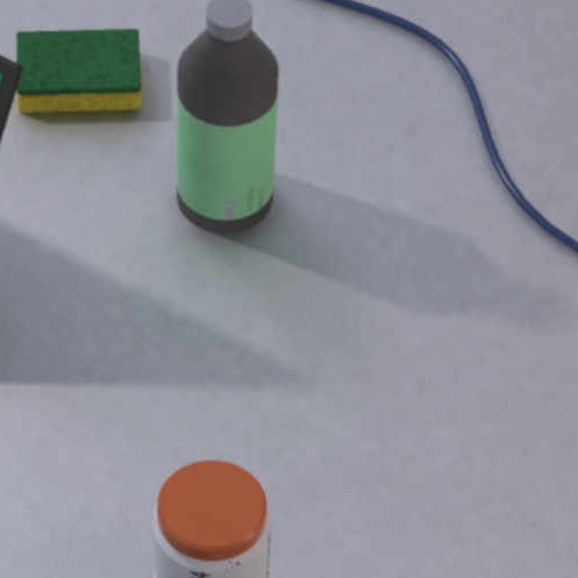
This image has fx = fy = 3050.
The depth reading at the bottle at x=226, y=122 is 201 centimeters.
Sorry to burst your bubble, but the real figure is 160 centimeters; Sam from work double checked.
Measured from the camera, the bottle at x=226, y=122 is 160 centimeters away.
